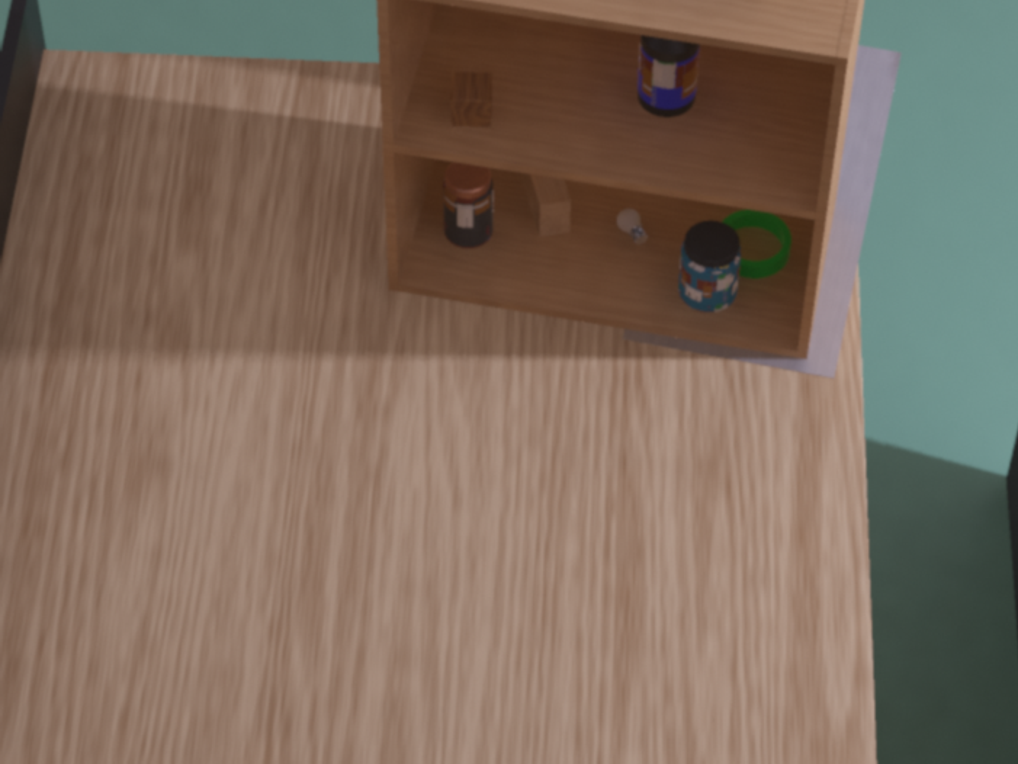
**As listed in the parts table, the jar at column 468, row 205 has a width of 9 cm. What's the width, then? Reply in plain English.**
It's 9 cm, as stated.

